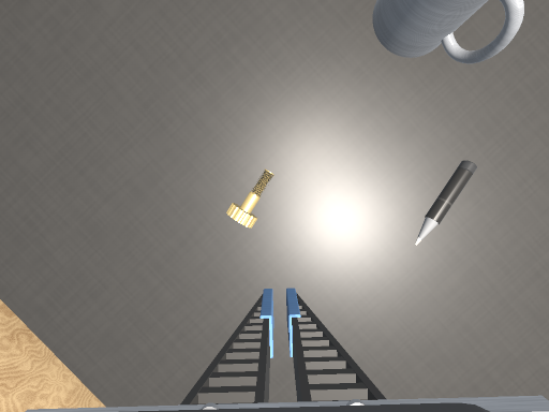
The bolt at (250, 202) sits 27.2 centimetres from the camera.
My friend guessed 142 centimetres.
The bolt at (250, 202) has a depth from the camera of 27.2 centimetres.
